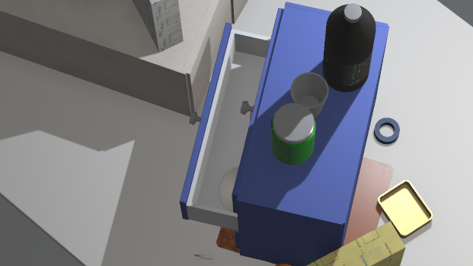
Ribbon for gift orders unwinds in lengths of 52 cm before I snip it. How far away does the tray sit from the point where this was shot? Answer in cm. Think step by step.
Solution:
Actual size ≈ 8.2 cm
Endpoints: (388, 220), (420, 198)
Size in pixels = √((420 − 388)² + (220 − 198)²) = 39 px
Focal length ≈ 1790 px
Depth = focal length × actual size ÷ size in pixels = 1790 × 8.2 ÷ 39 = 376.4 cm
